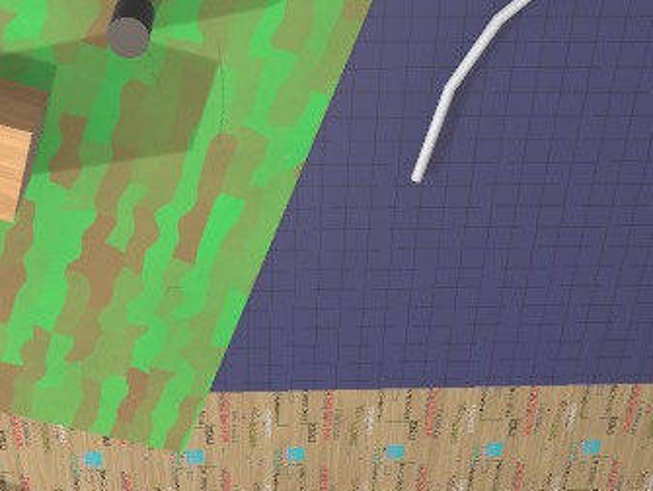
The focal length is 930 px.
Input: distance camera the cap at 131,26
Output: 330 millimeters
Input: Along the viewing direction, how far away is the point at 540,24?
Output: 375 millimeters
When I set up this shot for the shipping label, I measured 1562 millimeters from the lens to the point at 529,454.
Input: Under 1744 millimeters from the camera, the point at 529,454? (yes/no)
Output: Yes
